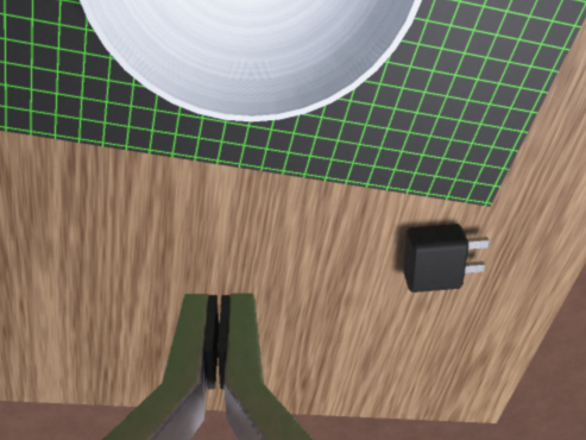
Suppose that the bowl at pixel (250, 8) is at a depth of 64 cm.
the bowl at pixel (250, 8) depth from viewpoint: 64 cm
